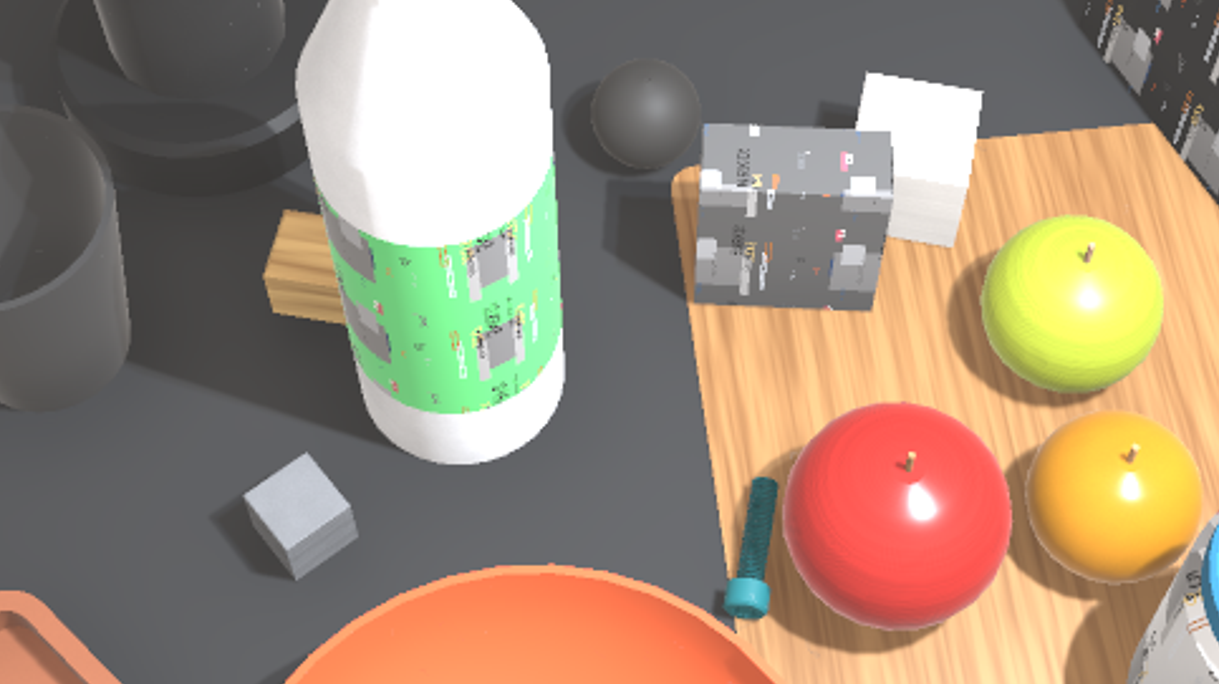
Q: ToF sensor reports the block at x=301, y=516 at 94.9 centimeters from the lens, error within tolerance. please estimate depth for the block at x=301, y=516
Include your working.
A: Depth ~ 94.9 cm (your figure)
So the depth is 94.9 cm.
